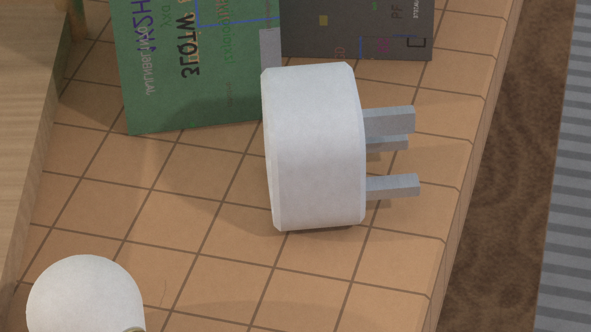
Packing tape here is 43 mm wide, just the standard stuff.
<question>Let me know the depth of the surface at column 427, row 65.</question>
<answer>478 mm.</answer>
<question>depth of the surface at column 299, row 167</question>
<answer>390 mm.</answer>
